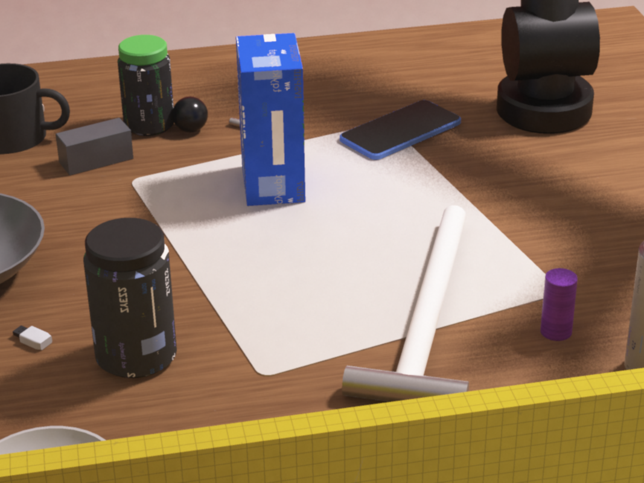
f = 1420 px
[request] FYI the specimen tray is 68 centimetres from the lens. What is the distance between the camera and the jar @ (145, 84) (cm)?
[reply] about 166 centimetres
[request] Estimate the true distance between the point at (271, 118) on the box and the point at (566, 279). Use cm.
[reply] about 37 centimetres
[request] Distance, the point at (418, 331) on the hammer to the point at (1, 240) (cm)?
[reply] about 47 centimetres
